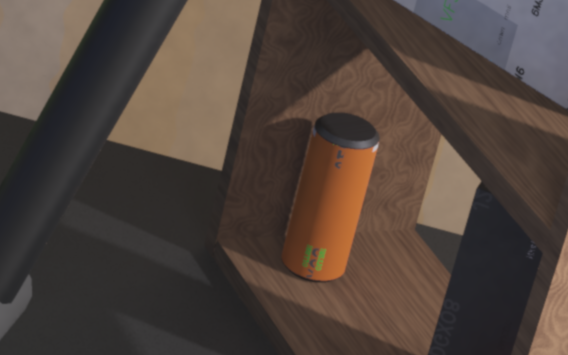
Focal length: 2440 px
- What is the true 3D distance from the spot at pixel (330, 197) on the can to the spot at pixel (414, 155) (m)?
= 0.13
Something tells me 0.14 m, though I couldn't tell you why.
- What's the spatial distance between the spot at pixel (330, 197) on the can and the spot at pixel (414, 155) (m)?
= 0.13
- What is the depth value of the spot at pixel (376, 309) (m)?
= 1.96
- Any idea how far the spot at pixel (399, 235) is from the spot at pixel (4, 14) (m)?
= 0.54
